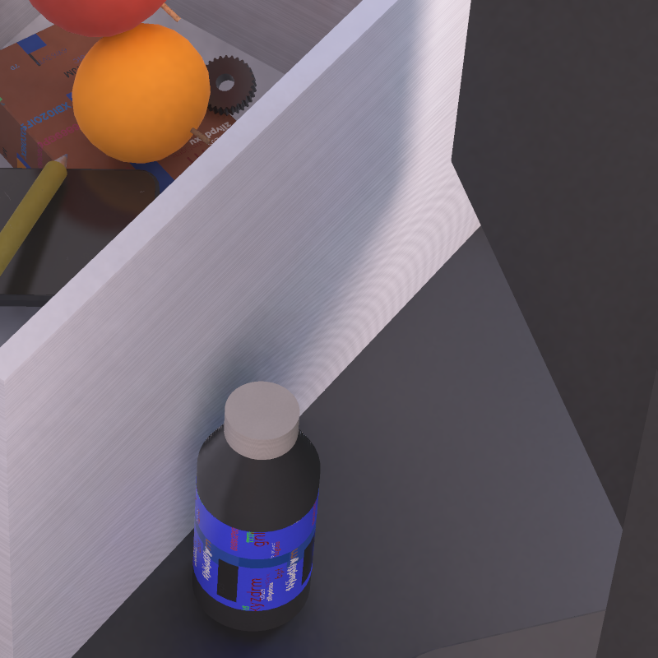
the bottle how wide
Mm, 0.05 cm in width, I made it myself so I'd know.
0.05 cm can't be right. It looks like about 0.05 metres.
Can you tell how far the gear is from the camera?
1.49 metres.
